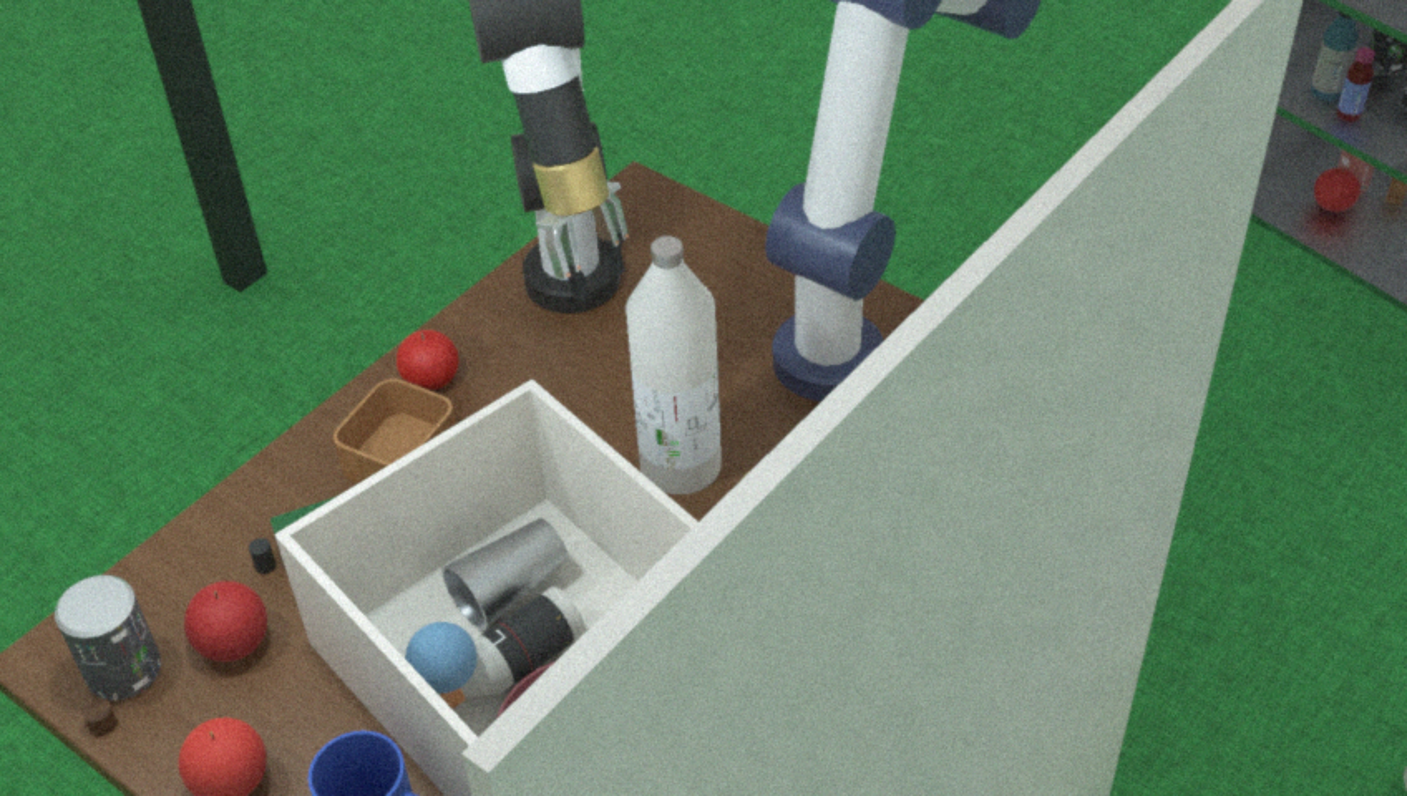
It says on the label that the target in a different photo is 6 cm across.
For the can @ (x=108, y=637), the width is 7 cm.
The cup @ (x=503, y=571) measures 6 cm across.
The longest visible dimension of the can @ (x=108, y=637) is 13 cm.
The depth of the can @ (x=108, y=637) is 165 cm.
